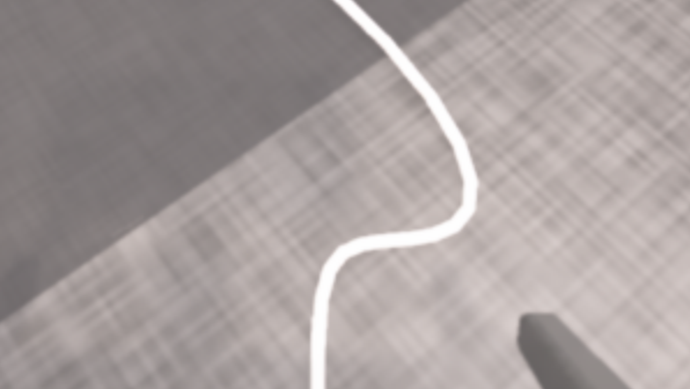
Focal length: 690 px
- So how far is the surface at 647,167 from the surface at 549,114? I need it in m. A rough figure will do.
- 0.03 m.
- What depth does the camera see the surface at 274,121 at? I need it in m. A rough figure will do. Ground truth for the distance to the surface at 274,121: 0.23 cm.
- Roughly 0.23 m. The 0.23 cm figure must have the wrong number or unit.
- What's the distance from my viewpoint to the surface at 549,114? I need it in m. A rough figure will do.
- 0.24 m.
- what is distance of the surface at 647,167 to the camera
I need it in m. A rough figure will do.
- 0.23 m.
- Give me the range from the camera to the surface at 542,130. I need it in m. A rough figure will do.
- 0.24 m.
